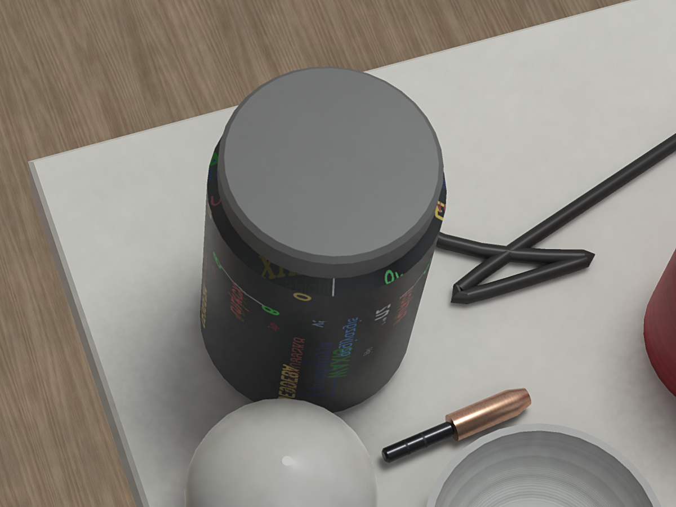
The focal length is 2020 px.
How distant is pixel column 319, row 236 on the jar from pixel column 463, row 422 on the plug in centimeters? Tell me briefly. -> Estimated: 14.2 centimeters.
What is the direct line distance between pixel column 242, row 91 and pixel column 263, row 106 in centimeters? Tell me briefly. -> Estimated: 98.4 centimeters.
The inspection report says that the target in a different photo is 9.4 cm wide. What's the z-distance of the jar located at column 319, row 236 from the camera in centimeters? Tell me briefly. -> Approximately 68.6 centimeters.
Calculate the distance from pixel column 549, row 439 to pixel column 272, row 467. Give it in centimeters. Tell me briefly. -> 12.3 centimeters
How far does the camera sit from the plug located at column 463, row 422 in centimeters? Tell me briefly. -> Roughly 79.5 centimeters.
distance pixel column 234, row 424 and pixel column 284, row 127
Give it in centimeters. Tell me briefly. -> Straight line: 11.1 centimeters.
